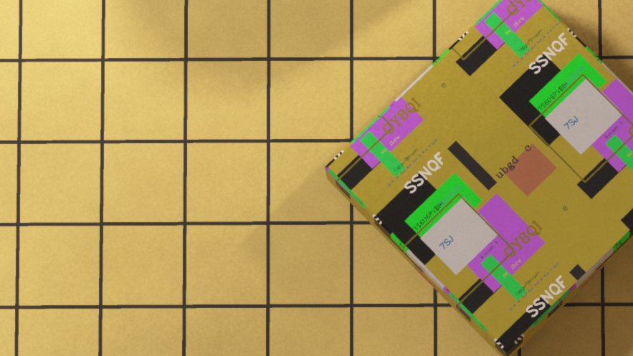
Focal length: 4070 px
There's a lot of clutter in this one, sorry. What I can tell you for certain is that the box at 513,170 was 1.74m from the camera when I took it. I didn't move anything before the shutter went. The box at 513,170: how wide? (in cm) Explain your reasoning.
Distance ~ 174.0 cm (your figure)
Opposite edges: (413, 266), (612, 72)
Size in pixels = sqrt((612 - 413)**2 + (266 - 72)**2) = 278 px
Physical size = distance * size in pixels / focal length = 174.0 * 278 / 4070 = 11.9 cm
